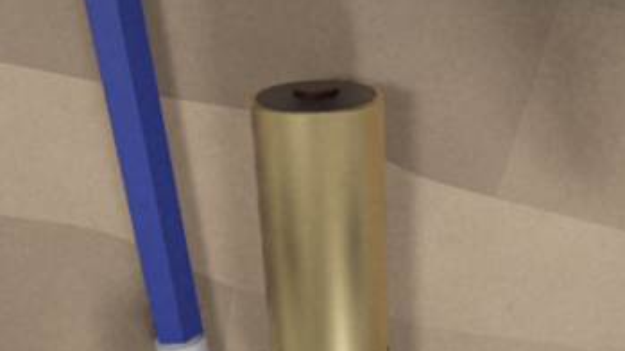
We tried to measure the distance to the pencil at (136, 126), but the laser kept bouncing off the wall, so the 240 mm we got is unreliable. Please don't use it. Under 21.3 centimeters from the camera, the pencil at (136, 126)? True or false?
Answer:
True.
